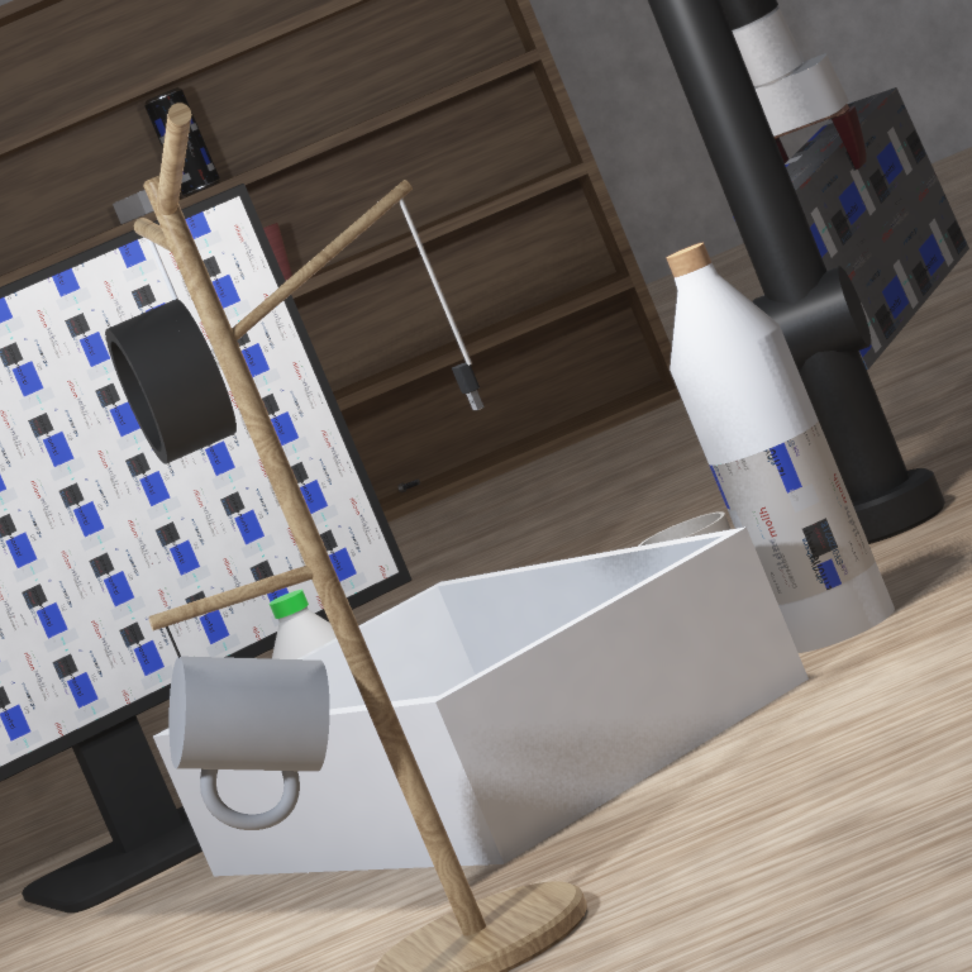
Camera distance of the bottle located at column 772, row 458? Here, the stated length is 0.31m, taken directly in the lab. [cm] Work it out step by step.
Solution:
True size: about 31.0 cm (your figure)
Edge pixels: (685, 250), (844, 640)
Size in pixels = sqrt((844 - 685)^2 + (640 - 250)^2) = 421 px
Focal length: about 3190 px
Depth = focal length * true size / size in pixels = 3190 * 31.0 / 421 = 234.9 cm
